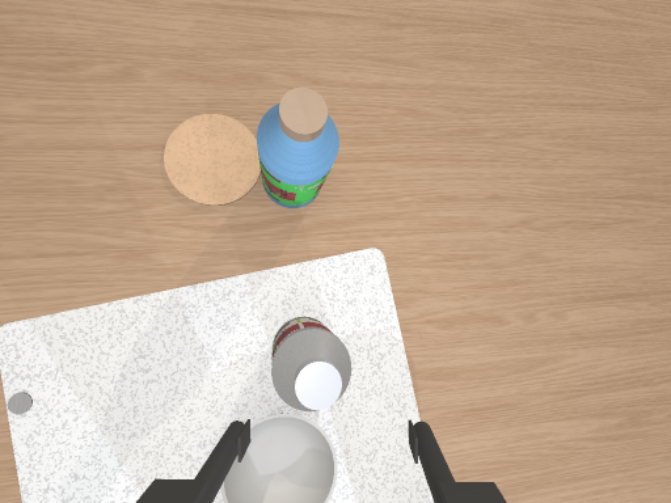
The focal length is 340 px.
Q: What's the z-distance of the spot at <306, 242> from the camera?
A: It's 35.1 cm away.
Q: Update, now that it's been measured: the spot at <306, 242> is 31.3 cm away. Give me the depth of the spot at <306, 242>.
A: The camera is 31.3 cm from the spot at <306, 242>.
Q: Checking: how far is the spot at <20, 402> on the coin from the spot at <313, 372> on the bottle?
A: It comes to 24.5 cm.
